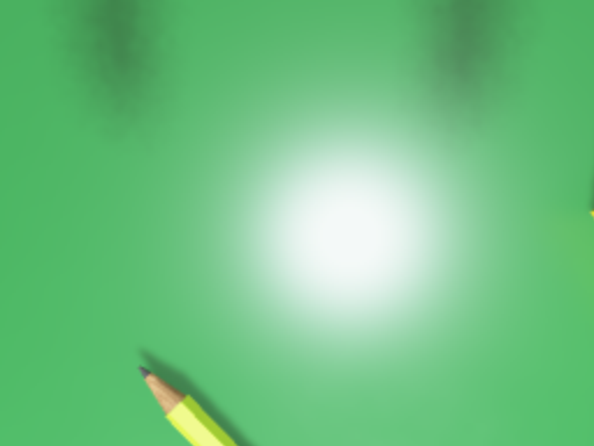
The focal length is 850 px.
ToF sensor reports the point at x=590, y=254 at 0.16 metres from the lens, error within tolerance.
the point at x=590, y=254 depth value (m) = 0.16
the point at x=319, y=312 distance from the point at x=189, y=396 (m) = 0.03
